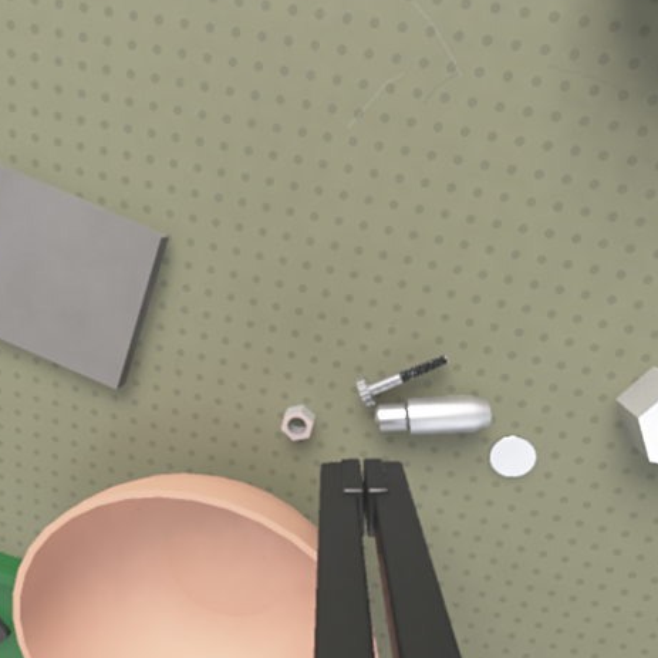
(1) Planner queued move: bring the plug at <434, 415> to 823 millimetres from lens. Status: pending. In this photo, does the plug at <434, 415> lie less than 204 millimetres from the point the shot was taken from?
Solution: yes
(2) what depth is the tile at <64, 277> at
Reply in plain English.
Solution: Estimated at 185 millimetres.
